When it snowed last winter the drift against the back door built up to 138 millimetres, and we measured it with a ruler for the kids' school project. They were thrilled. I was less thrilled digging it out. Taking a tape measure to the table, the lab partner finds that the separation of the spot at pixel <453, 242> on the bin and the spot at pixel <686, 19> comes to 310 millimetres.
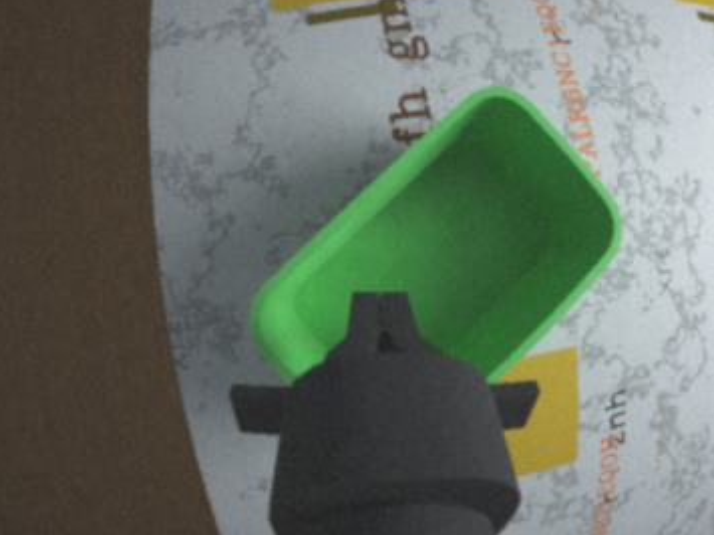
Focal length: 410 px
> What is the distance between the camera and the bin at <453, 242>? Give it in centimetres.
25
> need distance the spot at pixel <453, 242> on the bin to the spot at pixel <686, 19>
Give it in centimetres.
31
